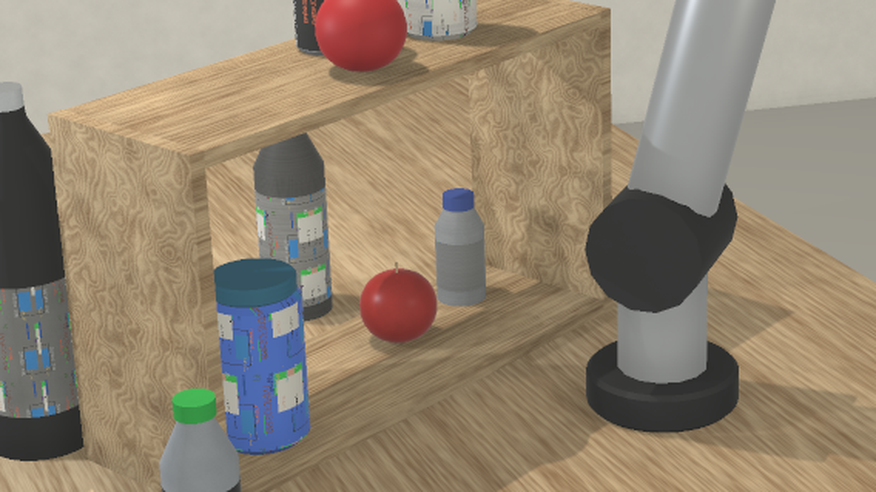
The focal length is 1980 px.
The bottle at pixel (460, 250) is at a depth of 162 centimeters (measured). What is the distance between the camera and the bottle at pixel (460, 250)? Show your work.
Distance ≈ 162.0 cm (as stated)
There's nothing to calculate: the depth is 162.0 cm.
